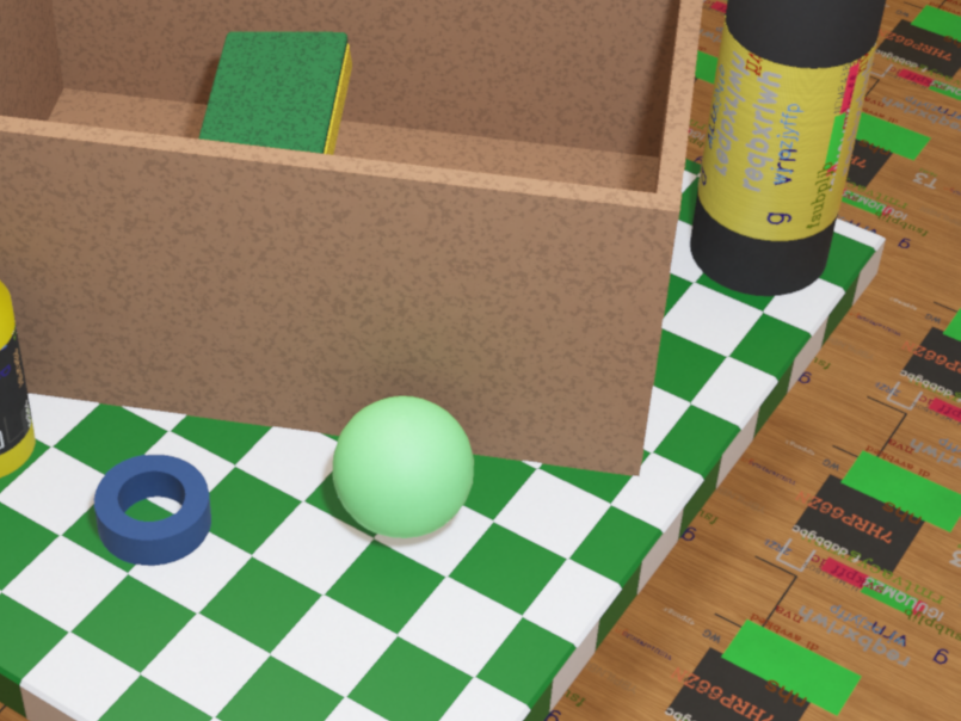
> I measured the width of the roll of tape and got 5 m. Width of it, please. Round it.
It looks closer to 5 centimeters, so I'd double-check that 5 m.
